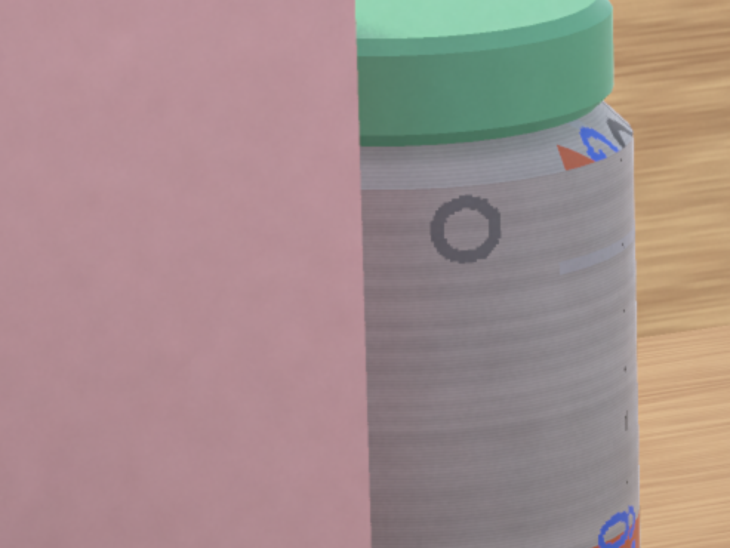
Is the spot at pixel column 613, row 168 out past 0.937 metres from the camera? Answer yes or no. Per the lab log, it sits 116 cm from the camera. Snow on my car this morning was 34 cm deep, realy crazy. Yes
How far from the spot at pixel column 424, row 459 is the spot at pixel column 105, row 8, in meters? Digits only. 0.247
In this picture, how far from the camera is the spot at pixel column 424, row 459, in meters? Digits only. 1.149
